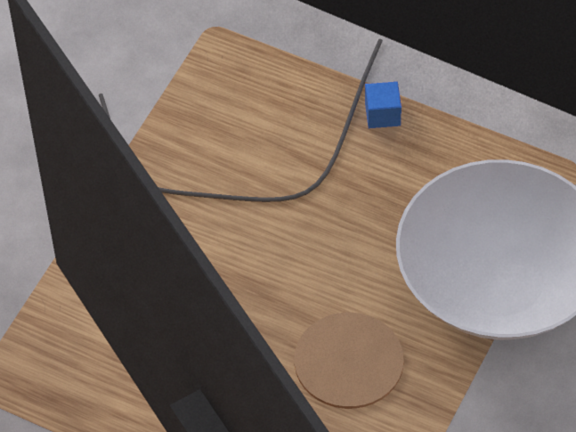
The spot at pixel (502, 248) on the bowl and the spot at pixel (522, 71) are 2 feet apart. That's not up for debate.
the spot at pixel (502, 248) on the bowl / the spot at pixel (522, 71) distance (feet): 2
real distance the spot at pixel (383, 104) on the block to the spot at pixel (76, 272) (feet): 1
